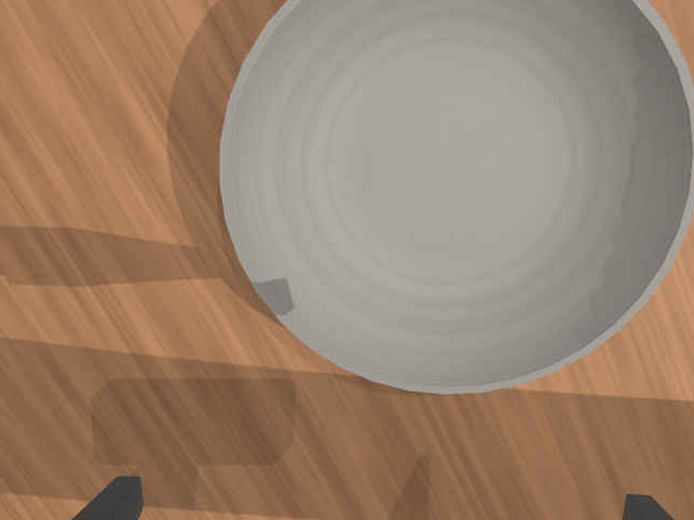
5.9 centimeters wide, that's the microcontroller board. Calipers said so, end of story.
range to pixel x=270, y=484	29.5 centimeters
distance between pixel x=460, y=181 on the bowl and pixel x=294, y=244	6.5 centimeters
